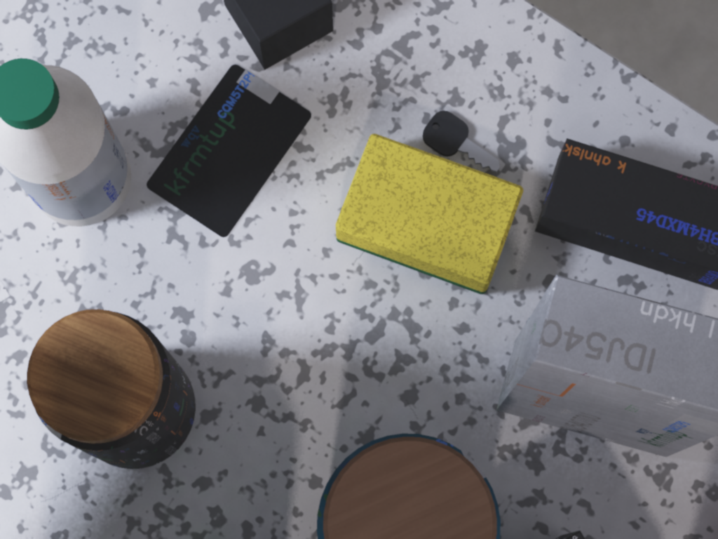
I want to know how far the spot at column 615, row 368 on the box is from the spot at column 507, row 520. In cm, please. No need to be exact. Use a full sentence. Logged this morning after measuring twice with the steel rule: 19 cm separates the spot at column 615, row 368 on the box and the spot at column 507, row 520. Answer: The vector from the spot at column 615, row 368 on the box to the spot at column 507, row 520 has a length of 19 cm.
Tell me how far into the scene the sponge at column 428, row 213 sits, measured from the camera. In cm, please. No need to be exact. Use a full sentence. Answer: The range from the camera to the sponge at column 428, row 213 is 79 cm.
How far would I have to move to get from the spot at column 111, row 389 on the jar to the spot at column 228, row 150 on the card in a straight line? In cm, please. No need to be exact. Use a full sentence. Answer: From the spot at column 111, row 389 on the jar to the spot at column 228, row 150 on the card it is 21 cm.
